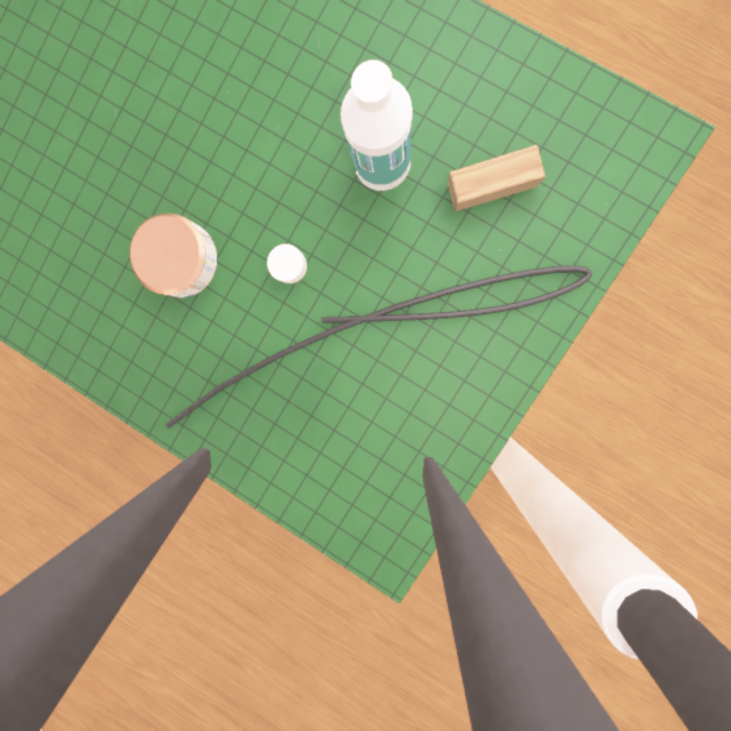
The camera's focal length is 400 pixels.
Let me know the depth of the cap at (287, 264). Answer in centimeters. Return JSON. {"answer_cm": 42.5}
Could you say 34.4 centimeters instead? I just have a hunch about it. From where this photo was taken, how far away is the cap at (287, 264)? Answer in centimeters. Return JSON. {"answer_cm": 42.5}
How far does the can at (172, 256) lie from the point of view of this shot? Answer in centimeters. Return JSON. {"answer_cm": 41.9}
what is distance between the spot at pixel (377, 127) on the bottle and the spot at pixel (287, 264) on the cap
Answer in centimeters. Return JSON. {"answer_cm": 16.2}
